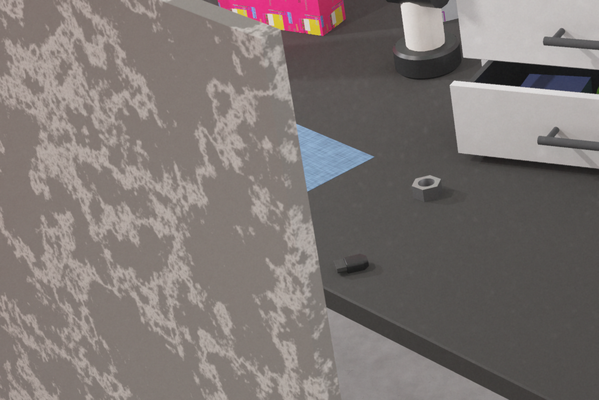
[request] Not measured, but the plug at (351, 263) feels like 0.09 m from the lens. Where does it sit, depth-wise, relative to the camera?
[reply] 2.6 m
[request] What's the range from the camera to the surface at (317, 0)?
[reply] 3.18 m
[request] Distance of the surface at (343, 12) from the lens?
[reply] 3.24 m
